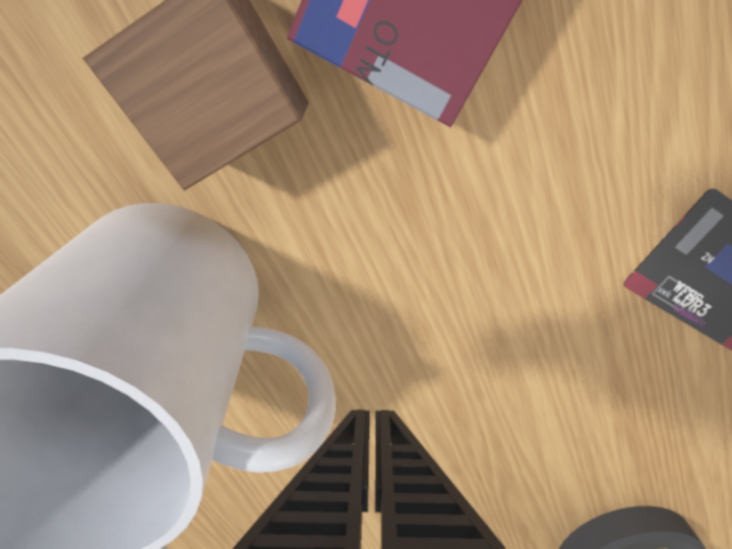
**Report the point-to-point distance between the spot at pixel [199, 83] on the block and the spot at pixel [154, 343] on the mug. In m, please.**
About 0.072 m, straight-line.

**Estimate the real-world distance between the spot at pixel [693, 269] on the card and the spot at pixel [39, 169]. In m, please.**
I'd say 0.28 m.

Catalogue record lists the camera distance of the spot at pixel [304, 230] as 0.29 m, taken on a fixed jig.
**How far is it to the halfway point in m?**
That comes to 0.145 m.

